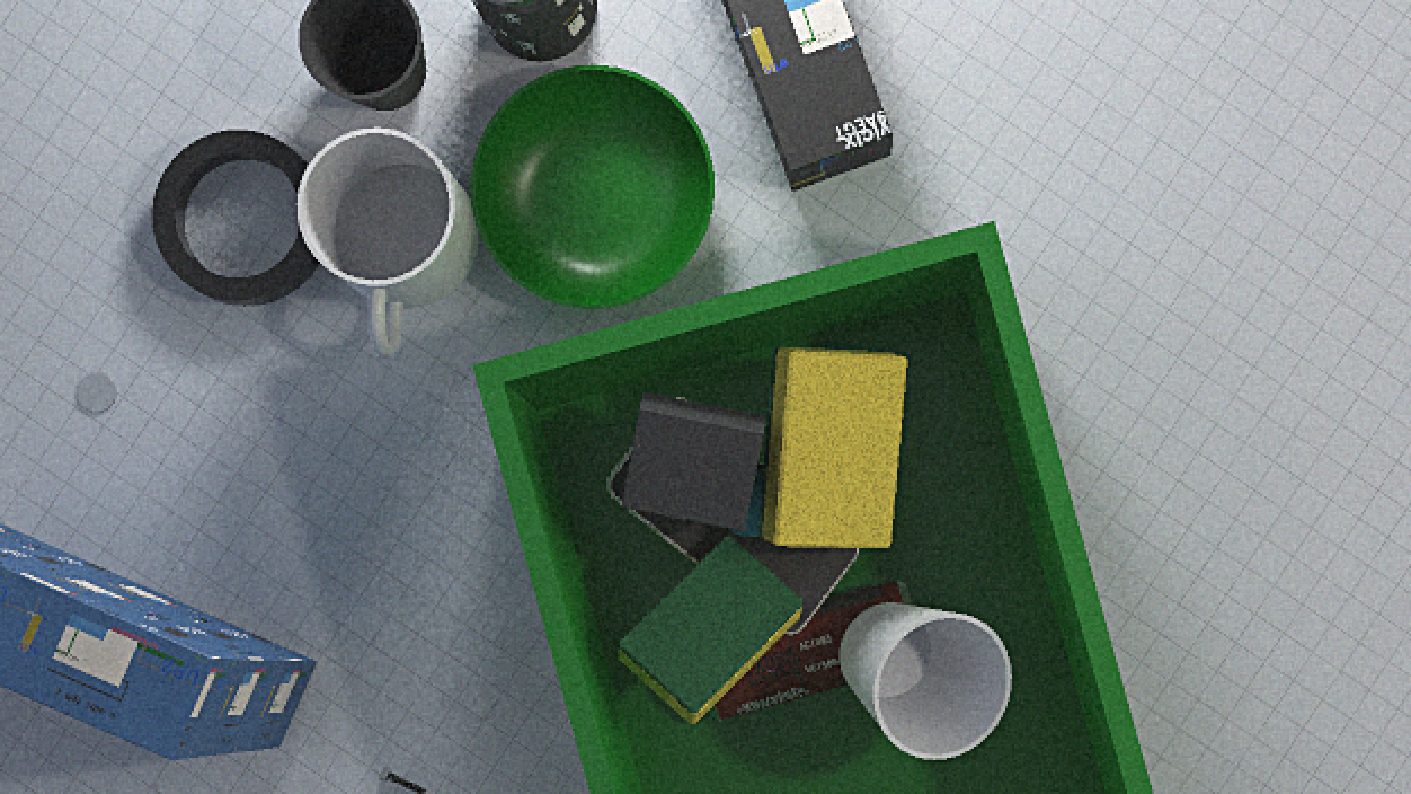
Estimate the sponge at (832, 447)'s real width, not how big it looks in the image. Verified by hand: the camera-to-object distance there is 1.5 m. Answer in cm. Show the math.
Depth ≈ 150.0 cm (as stated)
Edge pixels: (767, 442), (898, 453)
Size in the image = √((898 − 767)² + (453 − 442)²) = 131 px
Focal length ≈ 2850 px
Actual size = depth × size in the image ÷ focal length = 150.0 × 131 ÷ 2850 = 6.9 cm
